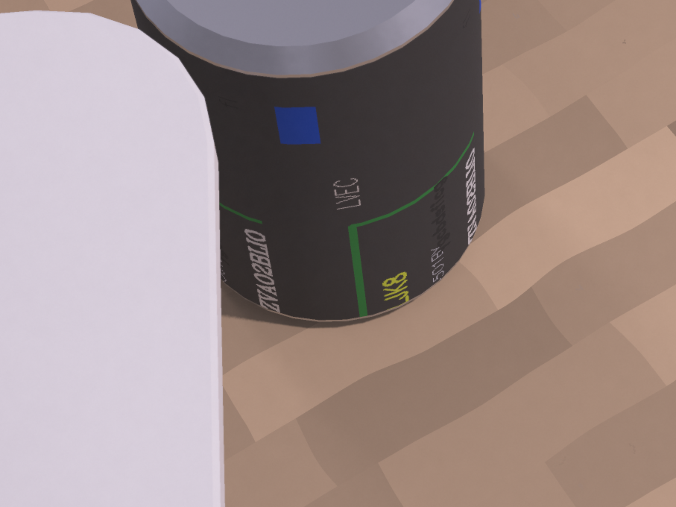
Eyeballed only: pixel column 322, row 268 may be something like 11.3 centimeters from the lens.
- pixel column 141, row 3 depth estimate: 41.4 centimeters
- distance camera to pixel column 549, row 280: 49.7 centimeters
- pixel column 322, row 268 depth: 46.9 centimeters
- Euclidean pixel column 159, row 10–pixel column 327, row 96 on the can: 3.8 centimeters
